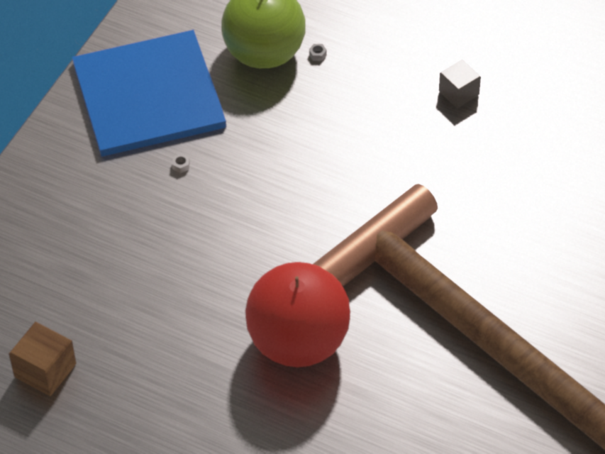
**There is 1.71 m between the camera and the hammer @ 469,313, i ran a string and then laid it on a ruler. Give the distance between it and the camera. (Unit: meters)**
1.71

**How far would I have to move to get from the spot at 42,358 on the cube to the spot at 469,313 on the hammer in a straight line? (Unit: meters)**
0.36

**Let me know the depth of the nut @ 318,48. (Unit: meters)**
1.93

